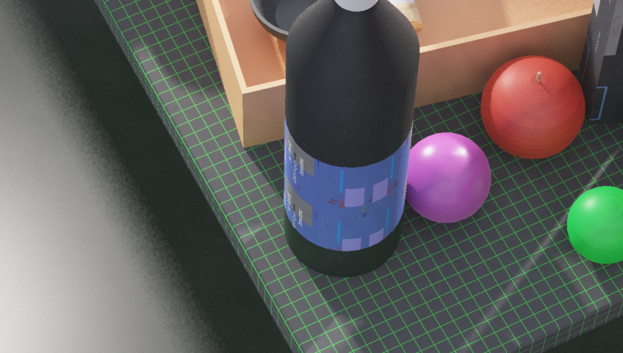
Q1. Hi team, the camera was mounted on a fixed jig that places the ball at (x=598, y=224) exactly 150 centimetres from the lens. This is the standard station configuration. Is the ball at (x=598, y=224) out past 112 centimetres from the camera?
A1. yes

